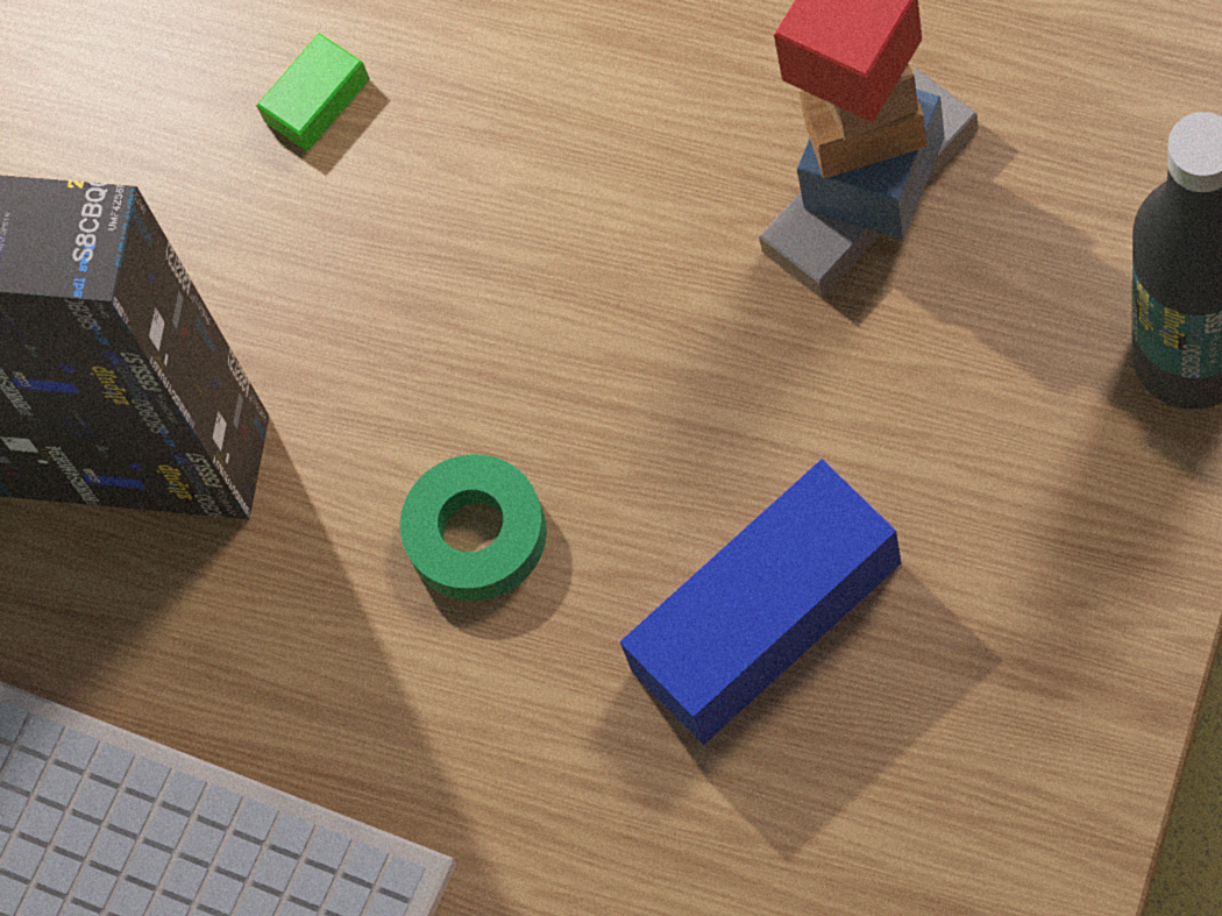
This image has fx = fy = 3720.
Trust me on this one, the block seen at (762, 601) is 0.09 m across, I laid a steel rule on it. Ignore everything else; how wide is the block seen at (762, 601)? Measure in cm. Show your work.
Real span ≈ 9.0 cm (your figure)
Answer: 9.0 cm
